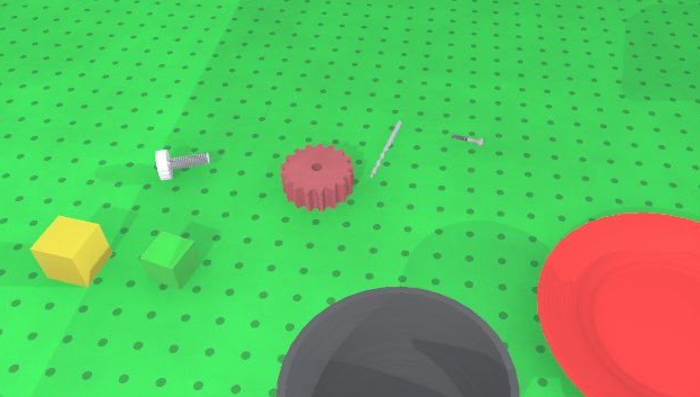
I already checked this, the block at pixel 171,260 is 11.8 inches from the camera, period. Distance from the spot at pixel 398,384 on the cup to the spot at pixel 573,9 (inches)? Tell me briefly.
14 inches
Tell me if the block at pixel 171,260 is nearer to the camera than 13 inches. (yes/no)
yes
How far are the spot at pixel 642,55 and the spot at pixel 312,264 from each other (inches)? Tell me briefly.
Straight line: 11.1 inches.
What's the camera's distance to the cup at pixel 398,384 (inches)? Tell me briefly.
9.3 inches from the camera.
